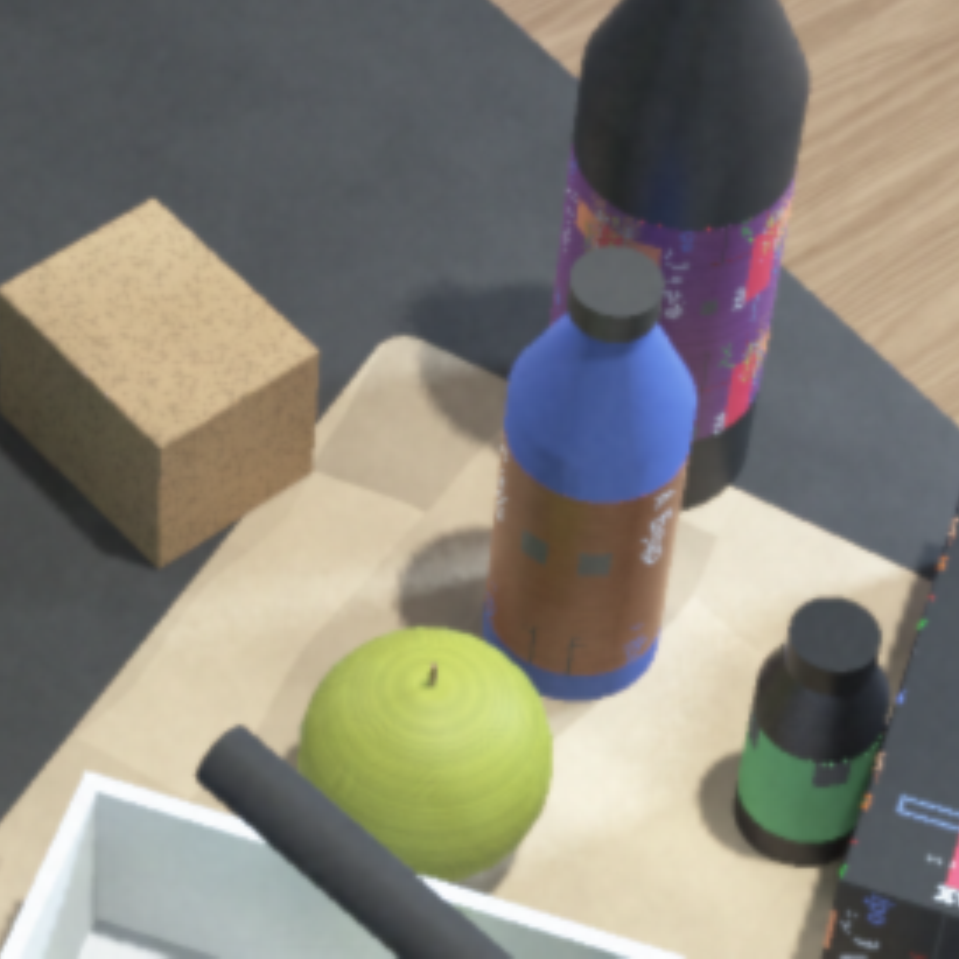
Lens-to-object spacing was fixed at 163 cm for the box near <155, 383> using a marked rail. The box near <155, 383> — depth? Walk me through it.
Depth ≈ 163.0 cm (your figure)
So the depth is 163.0 cm.
